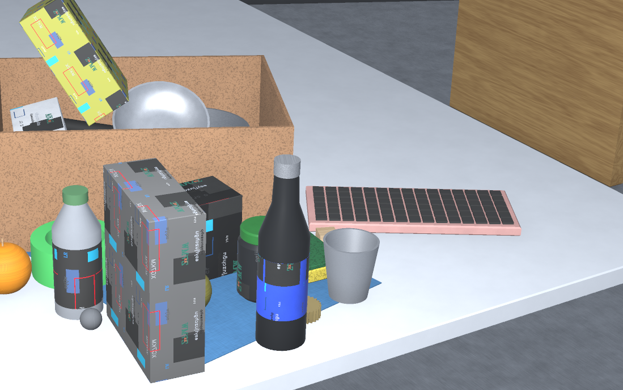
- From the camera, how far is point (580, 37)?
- That's 3.6 meters.
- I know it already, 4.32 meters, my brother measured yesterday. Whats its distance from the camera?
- The depth is 4.32 meters.
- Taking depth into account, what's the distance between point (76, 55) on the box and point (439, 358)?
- I get 1.59 meters.
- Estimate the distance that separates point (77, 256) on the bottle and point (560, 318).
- I get 2 meters.
